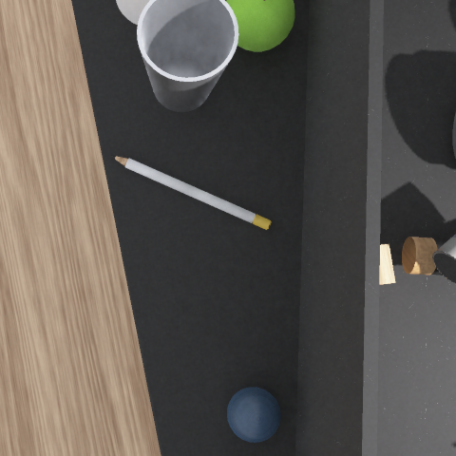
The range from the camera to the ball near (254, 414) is 49.5 cm.
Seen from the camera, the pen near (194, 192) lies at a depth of 55.2 cm.
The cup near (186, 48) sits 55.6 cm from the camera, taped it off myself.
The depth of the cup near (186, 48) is 55.6 cm.
